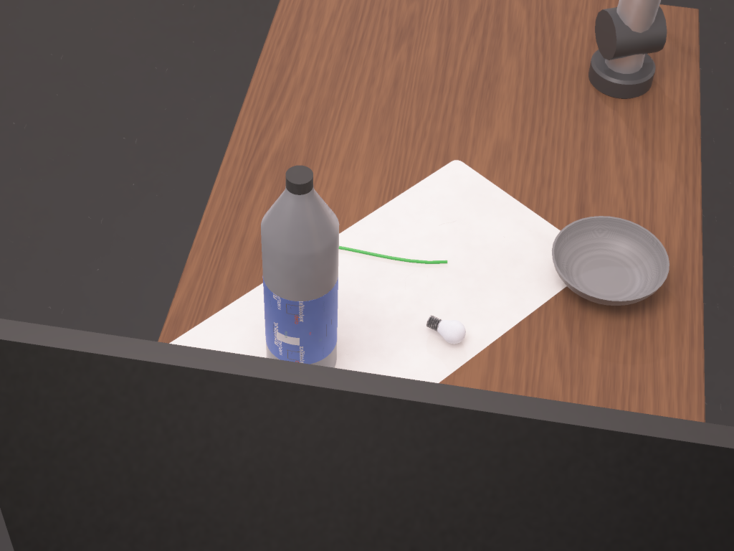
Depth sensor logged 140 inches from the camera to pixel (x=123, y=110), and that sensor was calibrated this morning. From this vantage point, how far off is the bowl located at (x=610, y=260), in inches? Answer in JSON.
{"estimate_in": 85}
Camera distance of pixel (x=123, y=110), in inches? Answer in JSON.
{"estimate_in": 140}
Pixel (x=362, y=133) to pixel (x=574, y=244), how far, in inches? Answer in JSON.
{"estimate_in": 17.9}
